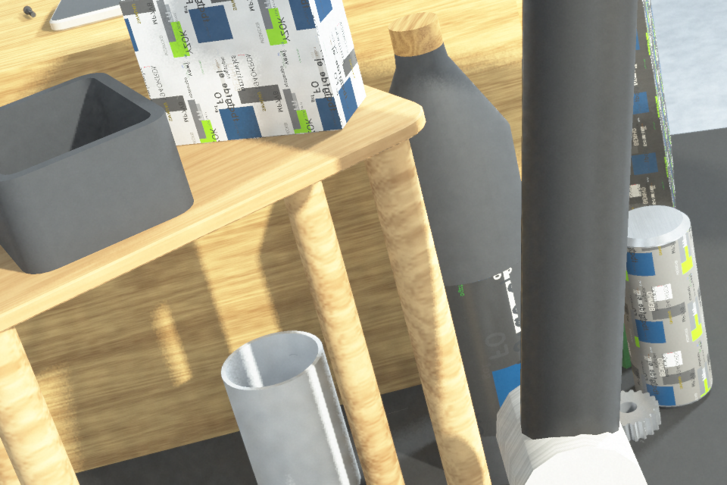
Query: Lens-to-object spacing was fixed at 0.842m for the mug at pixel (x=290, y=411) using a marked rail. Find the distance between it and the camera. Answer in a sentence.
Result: The range from the camera to the mug at pixel (x=290, y=411) is 0.842m.
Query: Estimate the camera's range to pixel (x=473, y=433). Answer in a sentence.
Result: The depth of pixel (x=473, y=433) is 0.733m.
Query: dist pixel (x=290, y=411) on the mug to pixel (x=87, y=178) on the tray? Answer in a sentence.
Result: Going straight from pixel (x=290, y=411) on the mug to pixel (x=87, y=178) on the tray covers 0.294m.
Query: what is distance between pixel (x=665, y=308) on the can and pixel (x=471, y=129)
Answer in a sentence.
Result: In the real scene, pixel (x=665, y=308) on the can and pixel (x=471, y=129) are separated by 0.189m, point to point.
